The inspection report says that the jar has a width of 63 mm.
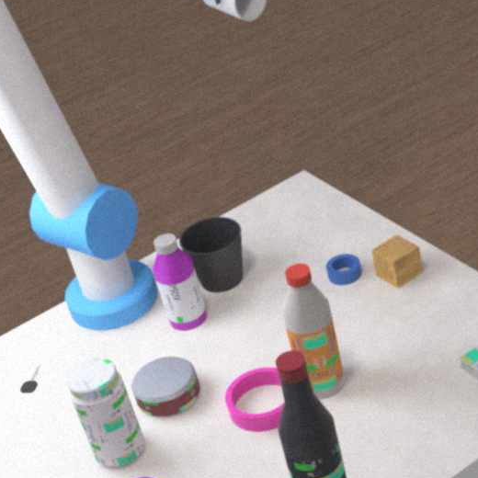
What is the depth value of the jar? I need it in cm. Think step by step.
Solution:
Actual size = 6.3 cm (as stated)
Endpoints: (80, 422), (130, 401)
Size in pixels = sqrt((130 - 80)**2 + (422 - 401)**2) = 54 px
Focal length ~ 1140 px
Distance from the camera = focal length * actual size / size in pixels = 1140 * 6.3 / 54 = 133.0 cm
